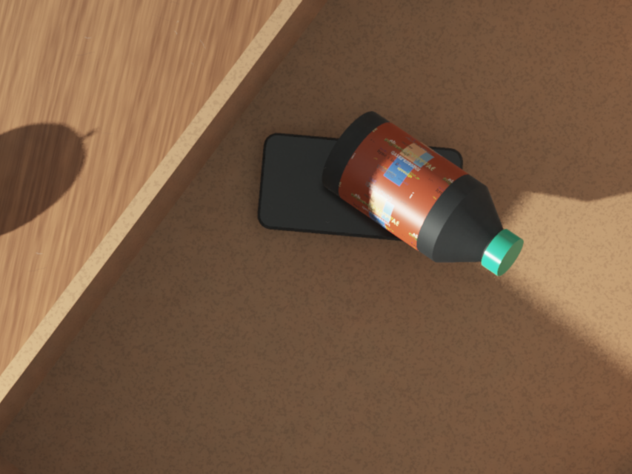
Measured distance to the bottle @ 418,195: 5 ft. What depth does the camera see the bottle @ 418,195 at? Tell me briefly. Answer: The stated value is 5 ft.
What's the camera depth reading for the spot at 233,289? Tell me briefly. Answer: 5.3 ft.
